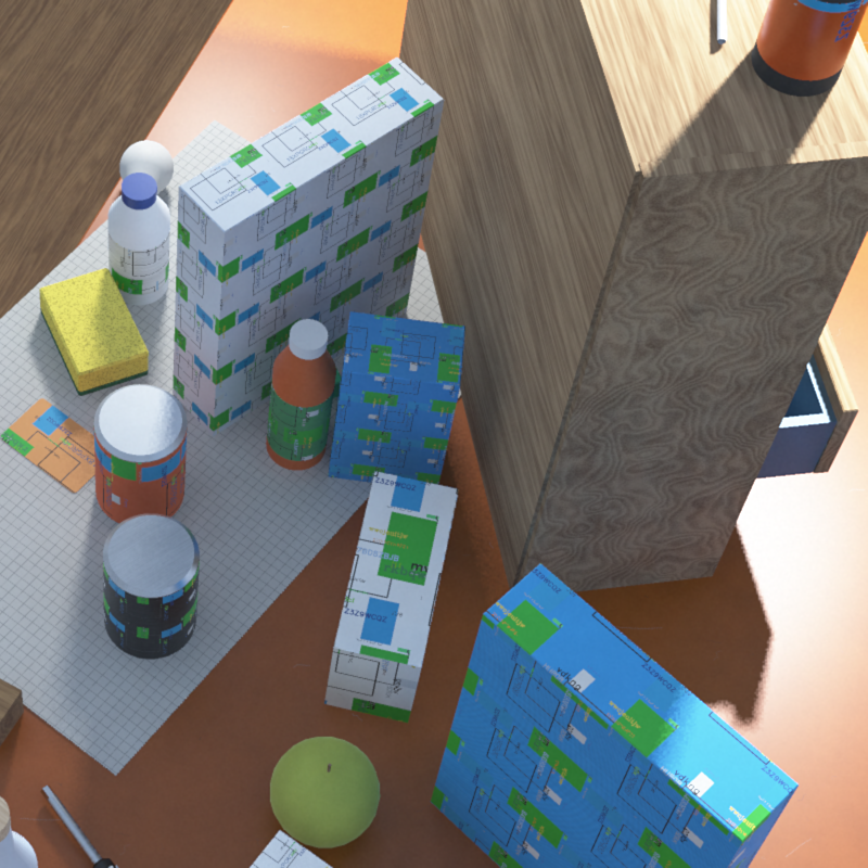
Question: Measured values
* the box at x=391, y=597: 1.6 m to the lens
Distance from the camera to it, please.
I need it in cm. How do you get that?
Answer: Distance from the camera ≈ 160.0 cm (from the question)
Answer: 160.0 cm
